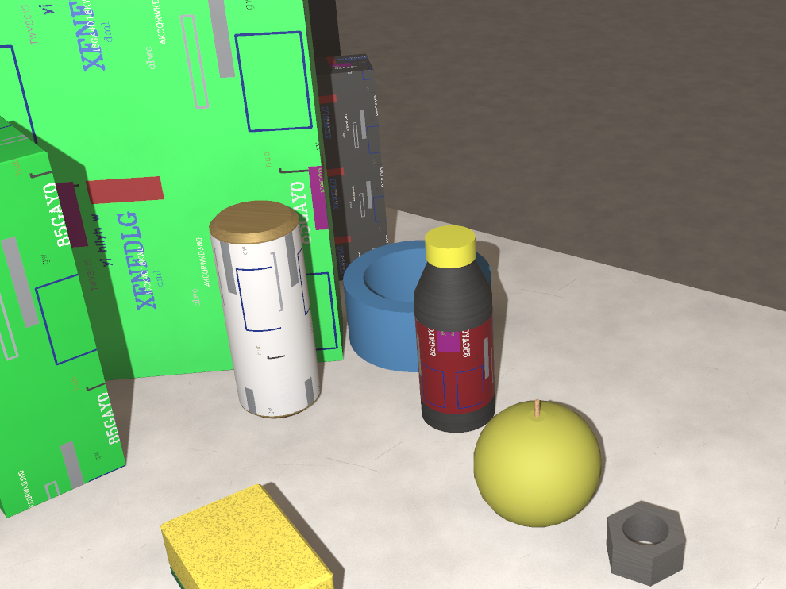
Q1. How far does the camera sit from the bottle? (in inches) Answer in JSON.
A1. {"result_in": 25.7}

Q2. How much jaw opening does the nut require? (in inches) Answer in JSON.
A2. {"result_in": 1.6}

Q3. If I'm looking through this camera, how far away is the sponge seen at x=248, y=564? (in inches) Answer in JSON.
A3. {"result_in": 21.4}

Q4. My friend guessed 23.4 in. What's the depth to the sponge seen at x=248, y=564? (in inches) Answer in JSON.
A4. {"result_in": 21.4}

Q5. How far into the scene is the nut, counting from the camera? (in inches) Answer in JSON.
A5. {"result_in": 23.7}

